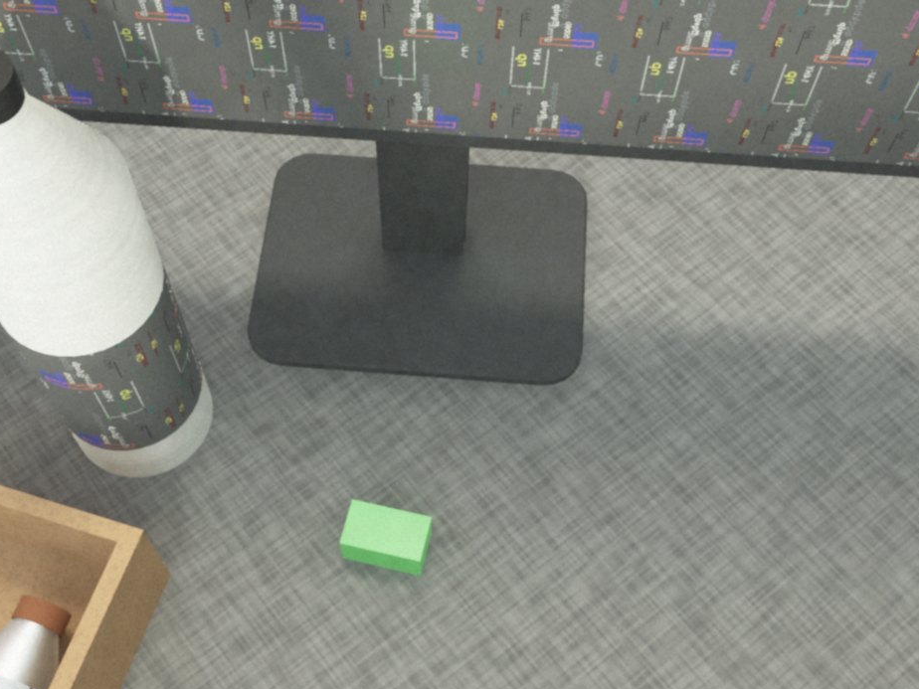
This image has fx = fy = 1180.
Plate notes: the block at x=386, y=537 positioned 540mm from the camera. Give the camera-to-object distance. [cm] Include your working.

Depth = 54.0 cm (your figure)
So the depth is 54.0 cm.
